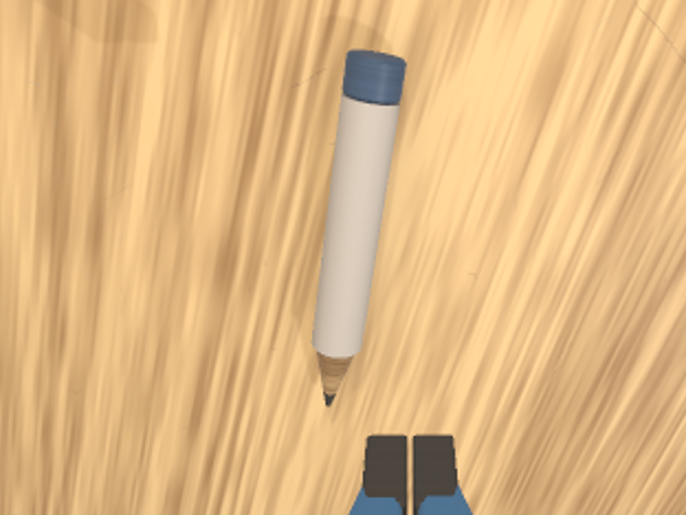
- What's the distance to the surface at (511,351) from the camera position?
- 22.2 cm
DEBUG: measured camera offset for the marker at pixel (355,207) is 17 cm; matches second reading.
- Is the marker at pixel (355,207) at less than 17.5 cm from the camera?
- Yes
